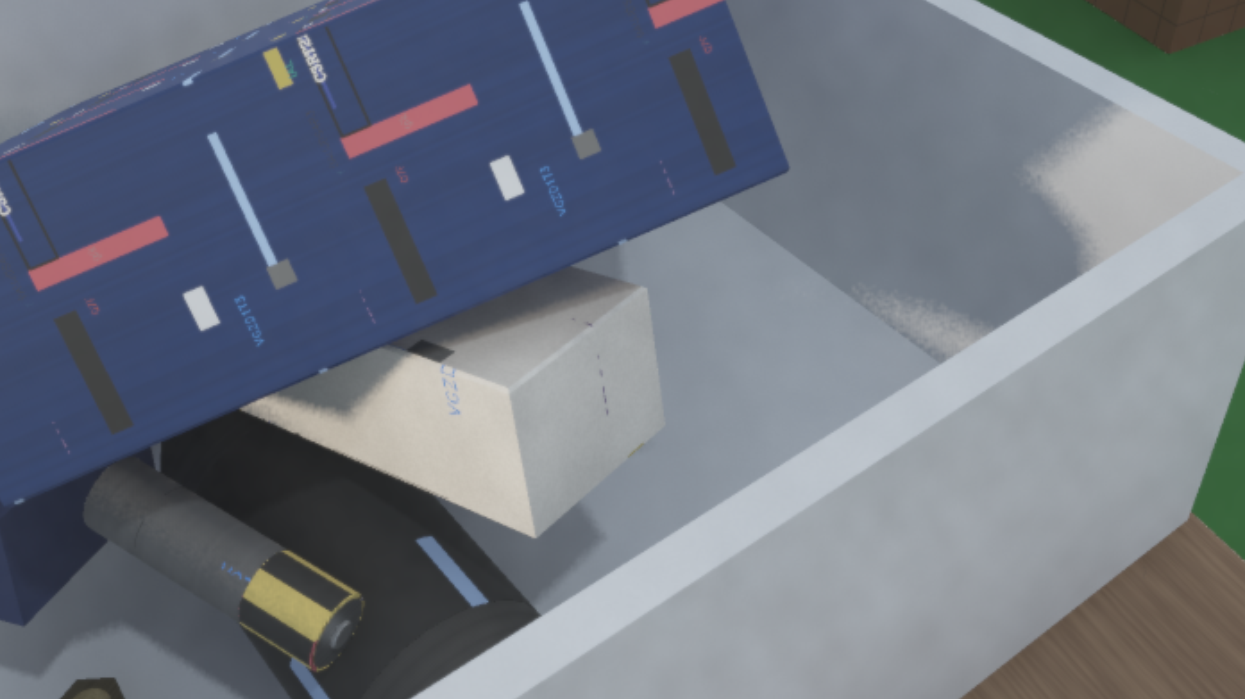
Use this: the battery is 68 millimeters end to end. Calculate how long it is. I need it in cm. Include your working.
Physical size = 6.8 cm (as stated)
There's nothing to calculate: the length is 6.8 cm.
